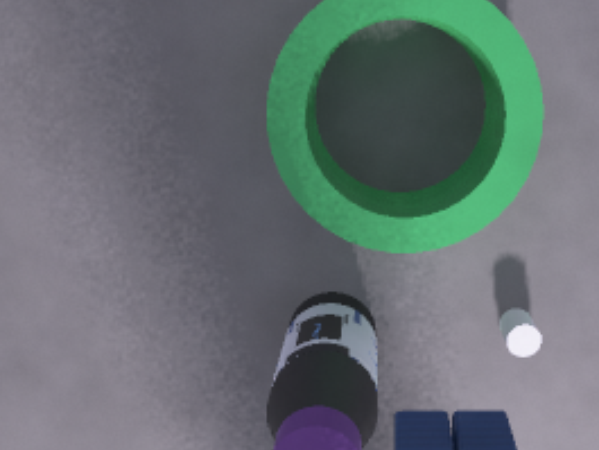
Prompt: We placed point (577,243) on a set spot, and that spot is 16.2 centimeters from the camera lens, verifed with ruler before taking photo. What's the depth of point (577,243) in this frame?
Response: 16.2 centimeters

